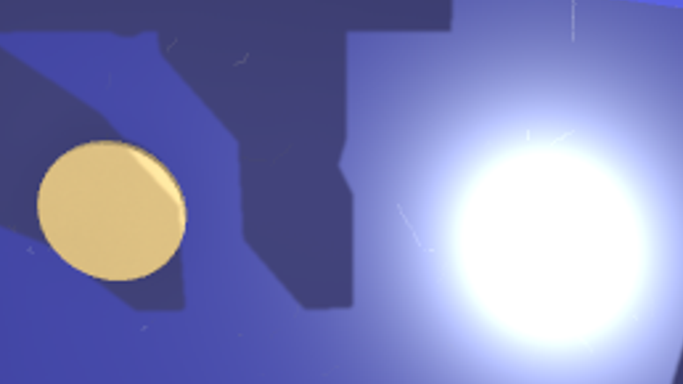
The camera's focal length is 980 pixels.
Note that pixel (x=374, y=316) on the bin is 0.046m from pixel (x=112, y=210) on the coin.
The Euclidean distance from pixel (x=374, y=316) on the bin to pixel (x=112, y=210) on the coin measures 0.046m.
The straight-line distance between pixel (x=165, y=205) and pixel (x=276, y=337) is 0.03m.
